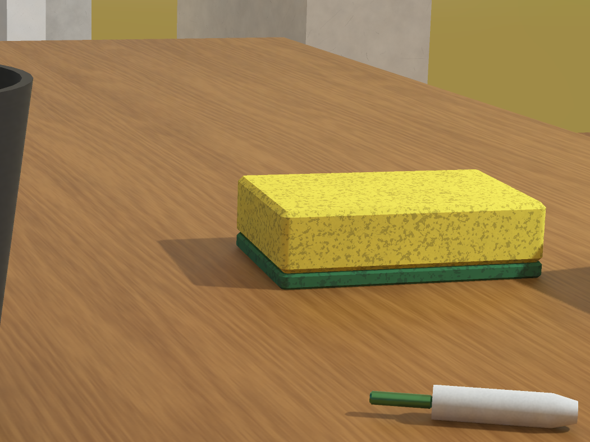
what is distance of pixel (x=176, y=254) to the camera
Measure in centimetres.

63.1

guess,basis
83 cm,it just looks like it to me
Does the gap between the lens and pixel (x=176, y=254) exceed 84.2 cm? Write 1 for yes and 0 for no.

0

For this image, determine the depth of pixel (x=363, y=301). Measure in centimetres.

57.4

